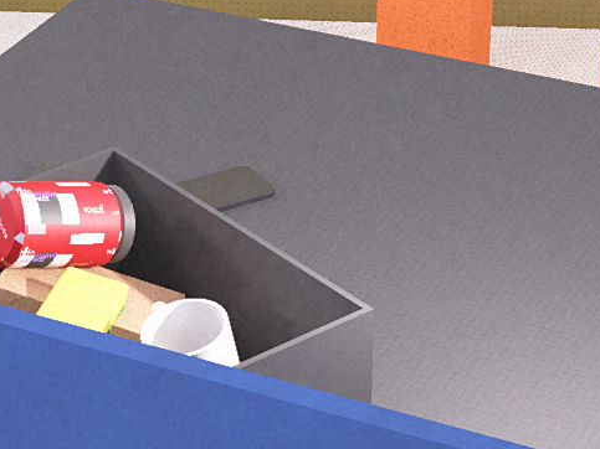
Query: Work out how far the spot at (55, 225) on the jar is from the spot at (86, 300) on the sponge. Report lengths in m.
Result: 0.09
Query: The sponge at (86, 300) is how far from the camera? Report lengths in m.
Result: 1.98
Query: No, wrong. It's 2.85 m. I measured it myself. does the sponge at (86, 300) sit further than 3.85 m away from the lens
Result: No
